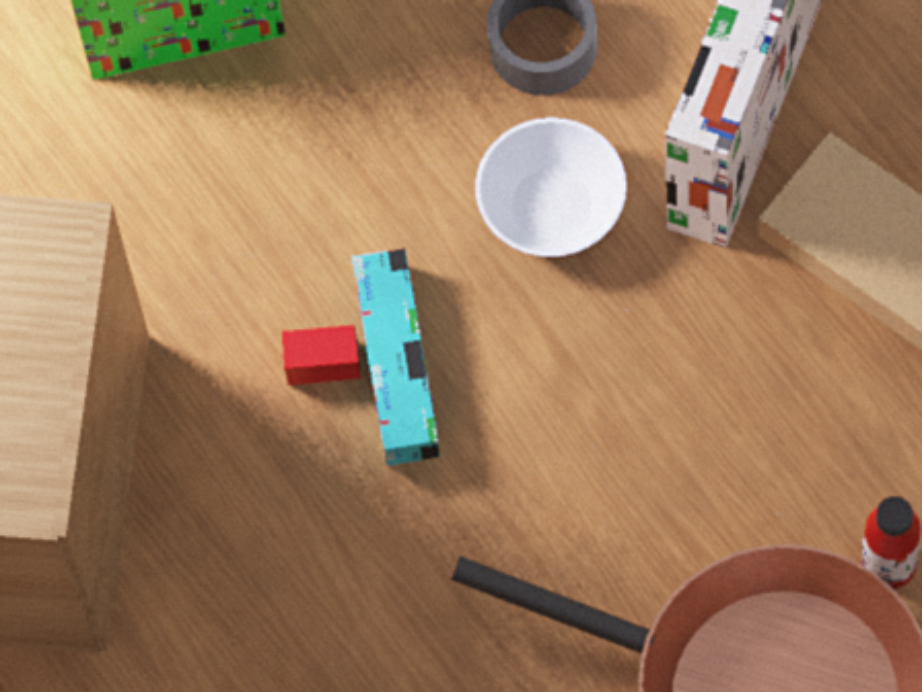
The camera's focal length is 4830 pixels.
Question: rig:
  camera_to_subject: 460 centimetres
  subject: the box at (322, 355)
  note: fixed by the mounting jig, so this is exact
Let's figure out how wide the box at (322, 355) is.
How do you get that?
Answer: Distance from the camera ~ 460.0 cm (your figure)
Endpoints: (285, 358), (357, 351)
Span in pixels = sqrt((357 - 285)**2 + (358 - 351)**2) = 72 px
Physical span = distance from the camera * span in pixels / focal length = 460.0 * 72 / 4830 = 6.9 cm
